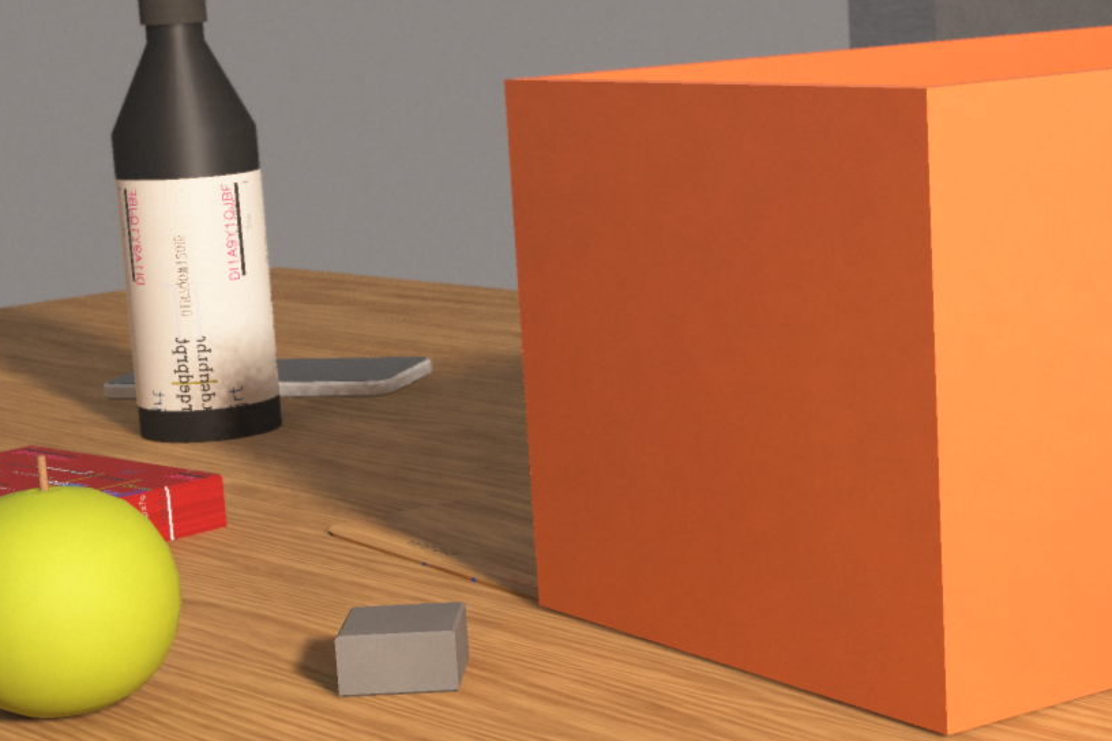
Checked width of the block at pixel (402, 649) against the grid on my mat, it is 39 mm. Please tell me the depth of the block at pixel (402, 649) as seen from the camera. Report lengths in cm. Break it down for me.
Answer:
Physical span ≈ 3.9 cm (as stated)
Edge pixels: (335, 652), (467, 646)
Span in pixels = √((467 - 335)² + (652 - 646)²) = 132 px
Focal length ≈ 2600 px
Depth = focal length × physical span / span in pixels = 2600 × 3.9 / 132 = 76.8 cm
